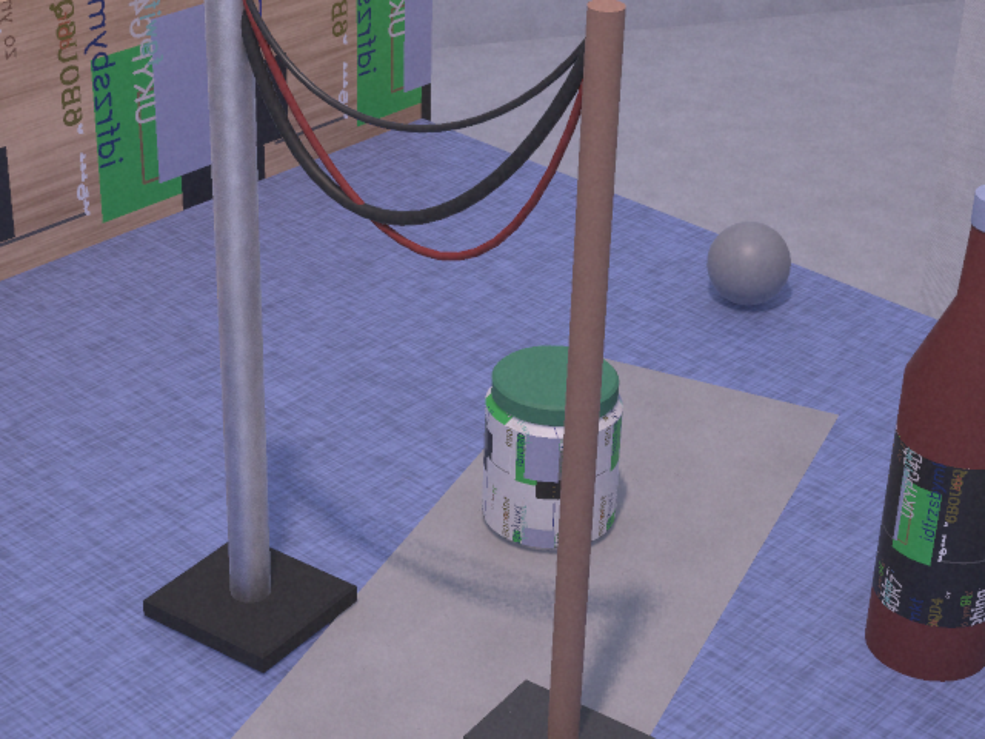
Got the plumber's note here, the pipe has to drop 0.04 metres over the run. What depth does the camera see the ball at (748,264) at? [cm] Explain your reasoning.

Actual span ≈ 6.5 cm
Edge pixels: (707, 263), (790, 263)
Span in the image = 790 − 707 = 83 px
Focal length ≈ 2000 px
Distance = focal length × actual span / span in the image = 2000 × 6.5 / 83 = 156.6 cm
